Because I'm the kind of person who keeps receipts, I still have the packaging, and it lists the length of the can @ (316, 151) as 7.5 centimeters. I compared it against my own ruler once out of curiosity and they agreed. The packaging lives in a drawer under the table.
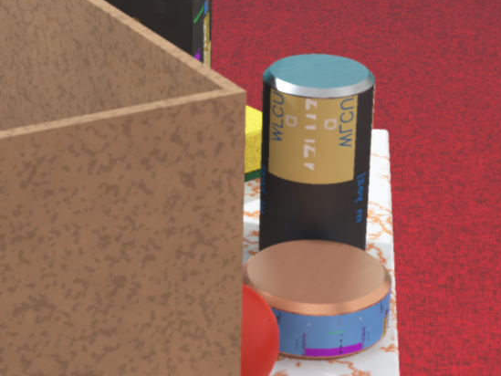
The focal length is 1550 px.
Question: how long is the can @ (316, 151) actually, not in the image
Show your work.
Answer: Actual size = 7.5 cm (your figure)
Answer: 7.5 cm
